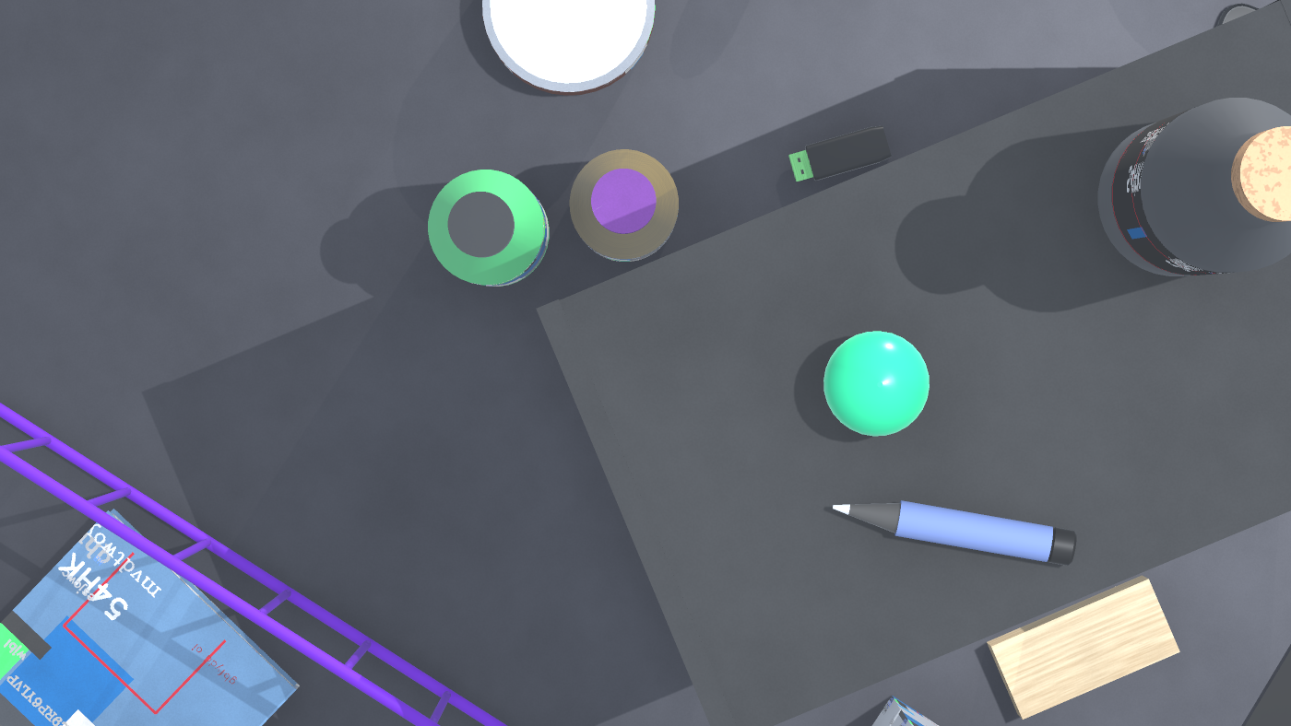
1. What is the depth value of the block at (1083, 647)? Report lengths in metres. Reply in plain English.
The depth of the block at (1083, 647) is 1.73 metres.
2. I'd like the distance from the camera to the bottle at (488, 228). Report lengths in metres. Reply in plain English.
The depth at the bottle at (488, 228) is 1.59 metres.
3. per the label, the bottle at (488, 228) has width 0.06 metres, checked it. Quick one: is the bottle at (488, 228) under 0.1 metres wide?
Yes.
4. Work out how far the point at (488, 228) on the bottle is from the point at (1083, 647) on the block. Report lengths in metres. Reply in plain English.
Taking depth into account, the point at (488, 228) on the bottle and the point at (1083, 647) on the block are 0.4 metres apart.
